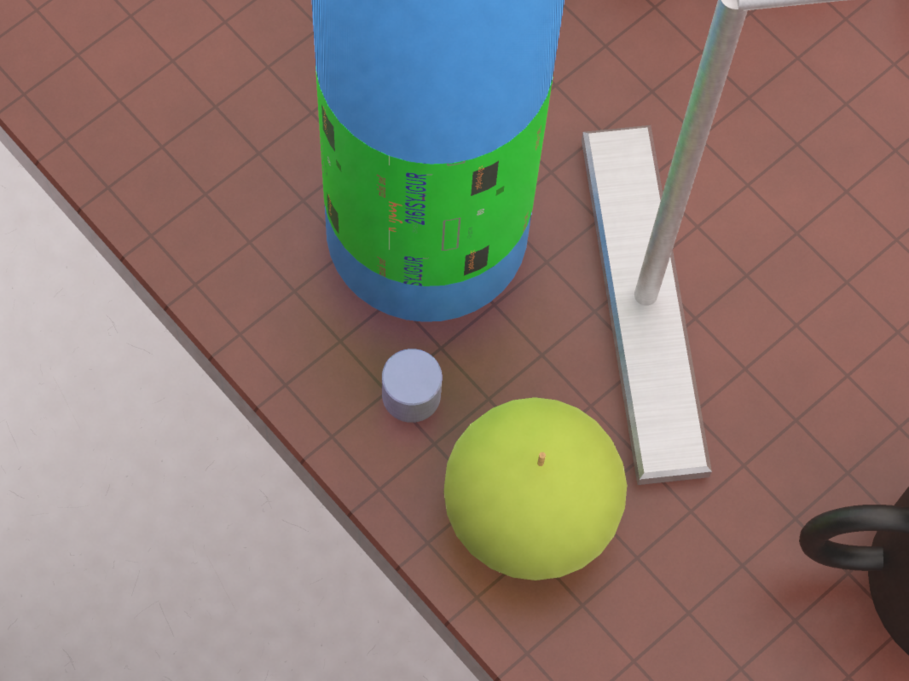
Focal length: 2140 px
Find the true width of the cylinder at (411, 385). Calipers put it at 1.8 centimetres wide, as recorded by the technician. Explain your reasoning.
Actual size = 1.8 cm (your figure)
So the width is 1.8 cm.
